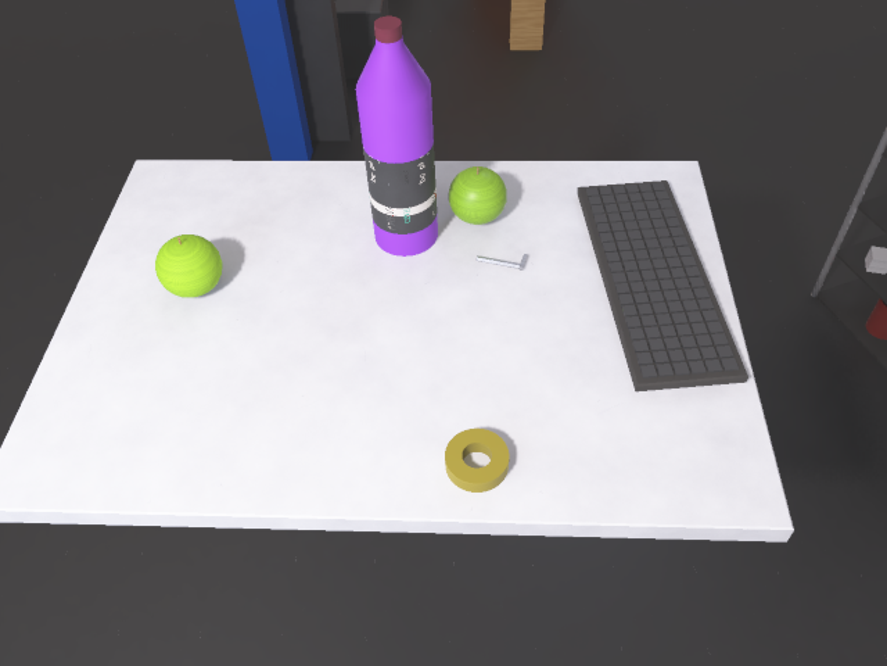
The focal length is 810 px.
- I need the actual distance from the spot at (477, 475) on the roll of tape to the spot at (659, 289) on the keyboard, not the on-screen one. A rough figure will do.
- About 35 cm.
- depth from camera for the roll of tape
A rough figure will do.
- About 85 cm.
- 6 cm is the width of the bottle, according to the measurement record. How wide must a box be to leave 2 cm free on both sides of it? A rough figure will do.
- 10 cm.
